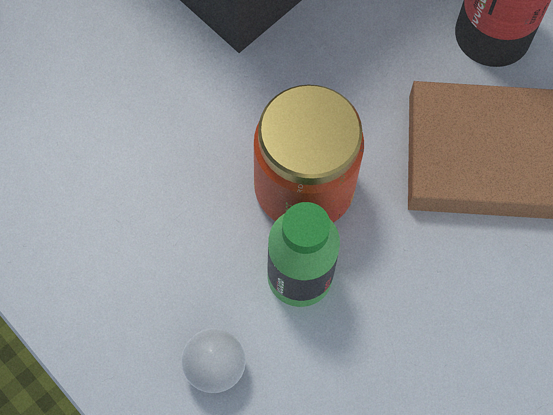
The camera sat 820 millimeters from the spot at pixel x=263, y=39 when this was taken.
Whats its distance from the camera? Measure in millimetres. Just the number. 820
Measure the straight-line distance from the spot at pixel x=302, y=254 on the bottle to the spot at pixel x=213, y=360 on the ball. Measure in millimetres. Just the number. 92
